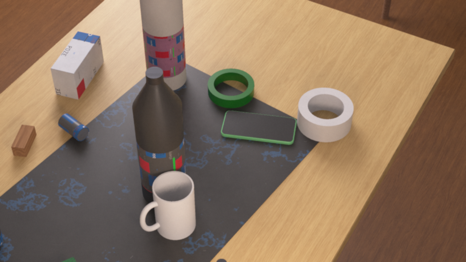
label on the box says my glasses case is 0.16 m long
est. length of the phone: 0.15 m
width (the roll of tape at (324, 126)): 0.11 m
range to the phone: 1.72 m
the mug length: 0.13 m
